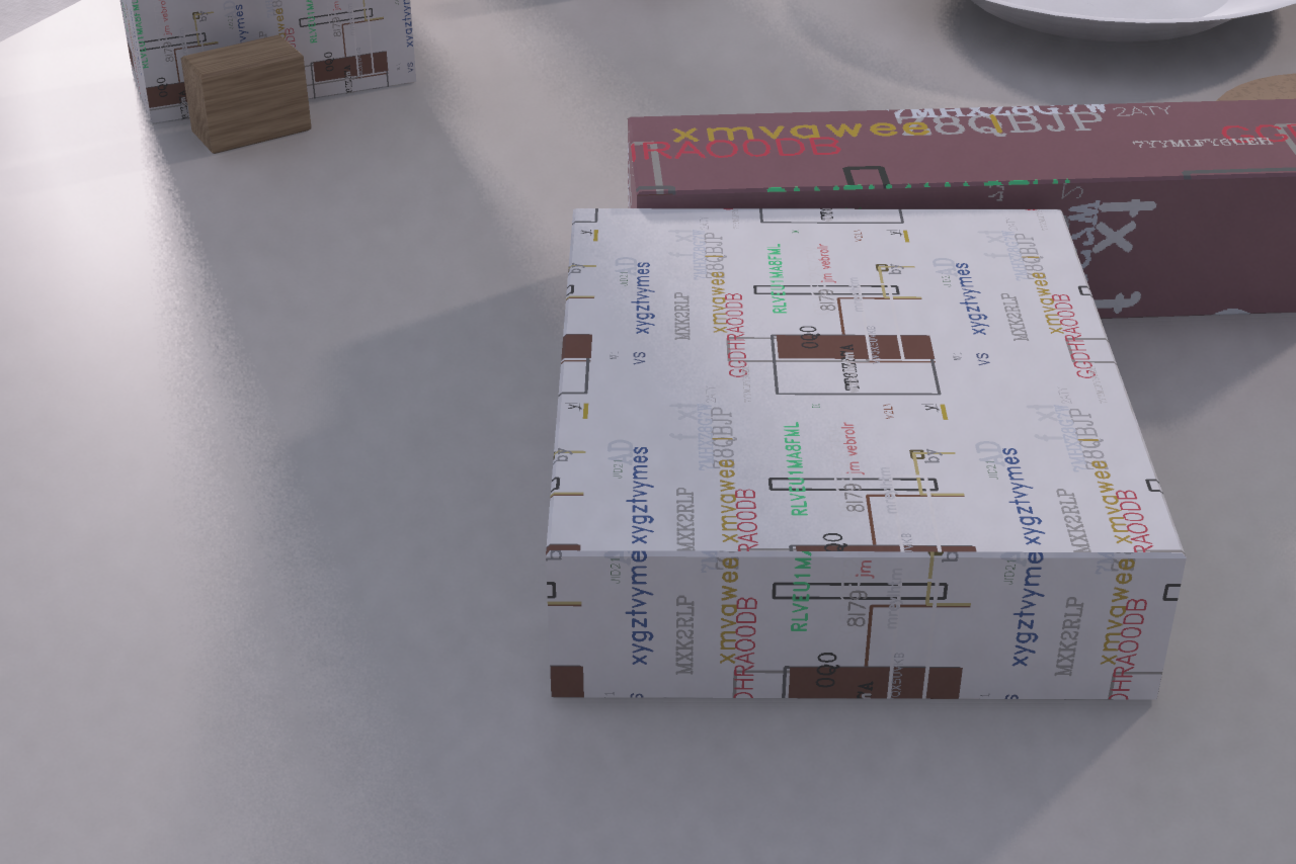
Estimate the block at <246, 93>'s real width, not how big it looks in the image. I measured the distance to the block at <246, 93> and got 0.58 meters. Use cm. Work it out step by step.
Distance = 58.0 cm (given)
Endpoints: (188, 107), (305, 81)
Size in pixels = √((305 − 188)² + (107 − 81)²) = 120 px
Focal length ≈ 1900 px
Actual size = distance × size in pixels ÷ focal length = 58.0 × 120 ÷ 1900 = 3.7 cm
